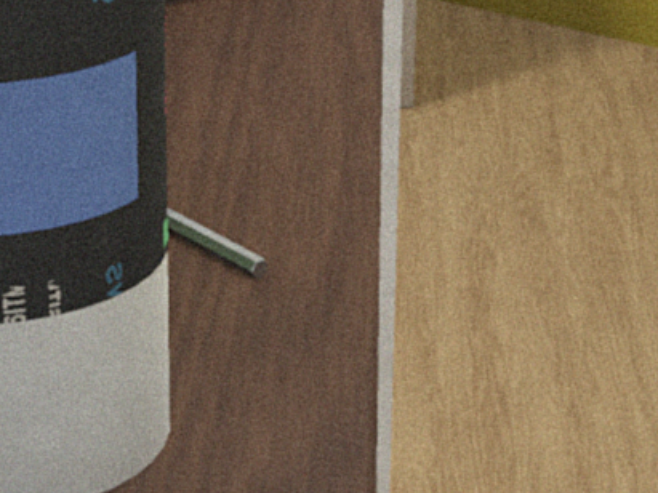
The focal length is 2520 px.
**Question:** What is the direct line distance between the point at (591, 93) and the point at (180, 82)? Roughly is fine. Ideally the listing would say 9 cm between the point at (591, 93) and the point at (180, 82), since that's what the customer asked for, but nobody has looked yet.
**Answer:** ~277 cm

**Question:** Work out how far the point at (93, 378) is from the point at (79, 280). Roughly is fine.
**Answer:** Approximately 2 cm.

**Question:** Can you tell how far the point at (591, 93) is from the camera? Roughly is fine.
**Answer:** The depth is 344 cm.

